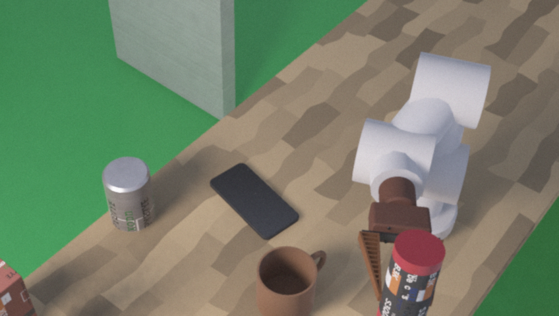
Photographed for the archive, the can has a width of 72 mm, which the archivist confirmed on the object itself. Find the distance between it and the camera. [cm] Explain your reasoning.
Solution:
Real size = 7.2 cm (your figure)
Opposite edges: (106, 197), (152, 190)
Size in pixels = √((152 - 106)² + (197 - 190)²) = 47 px
Focal length ≈ 760 px
Distance = focal length × real size / size in pixels = 760 × 7.2 / 47 = 116.4 cm
